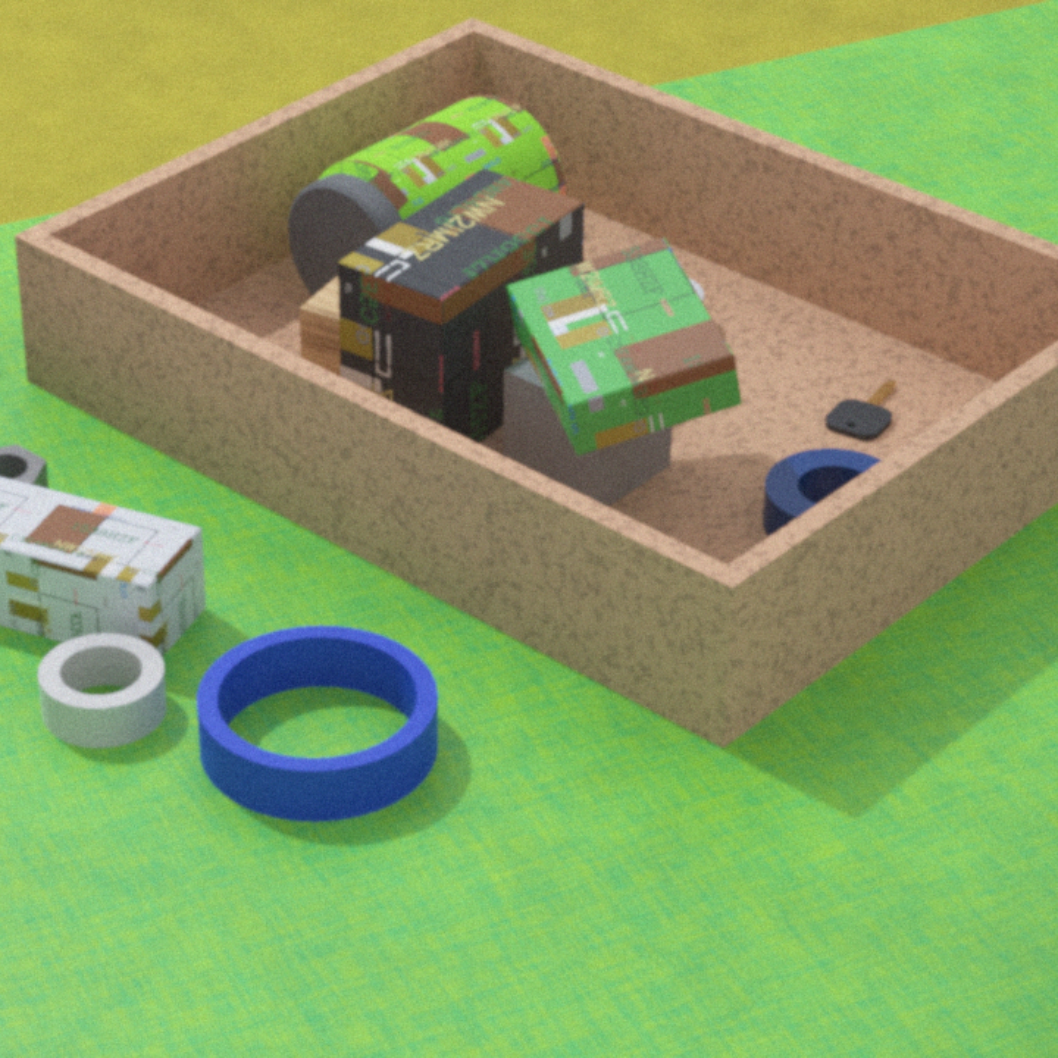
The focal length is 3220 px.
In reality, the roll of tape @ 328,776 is 8.9 cm wide.
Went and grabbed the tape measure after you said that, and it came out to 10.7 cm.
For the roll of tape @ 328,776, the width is 10.7 cm.
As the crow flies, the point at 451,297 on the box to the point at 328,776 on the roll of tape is 30.2 cm.
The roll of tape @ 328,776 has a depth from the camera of 142.3 cm.
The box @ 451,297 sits 161.6 cm from the camera.
